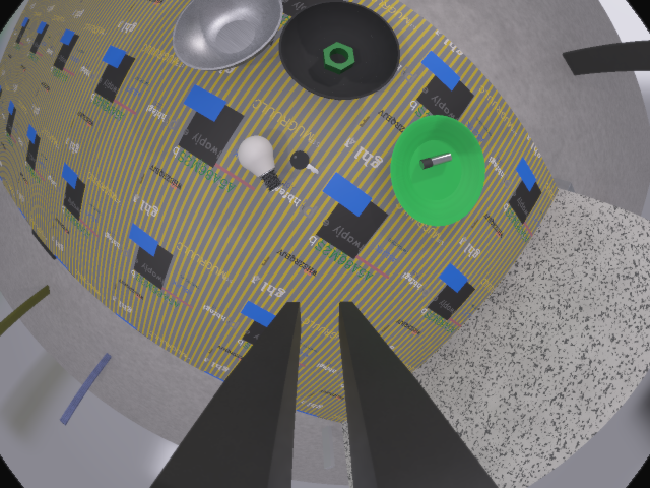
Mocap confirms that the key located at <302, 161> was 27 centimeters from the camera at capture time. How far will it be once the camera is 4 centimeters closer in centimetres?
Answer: 23
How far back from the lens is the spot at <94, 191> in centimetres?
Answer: 25.8
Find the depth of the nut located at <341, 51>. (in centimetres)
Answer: 21.5
